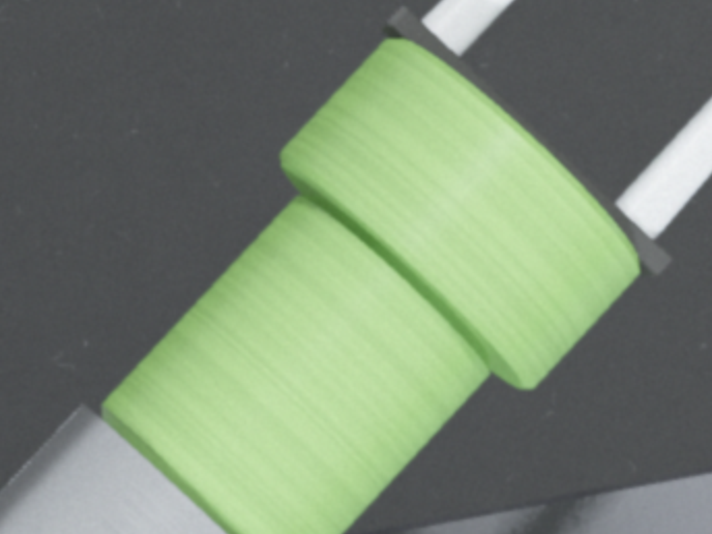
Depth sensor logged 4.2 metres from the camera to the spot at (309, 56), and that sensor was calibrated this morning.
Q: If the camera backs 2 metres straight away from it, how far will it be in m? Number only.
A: 6.2
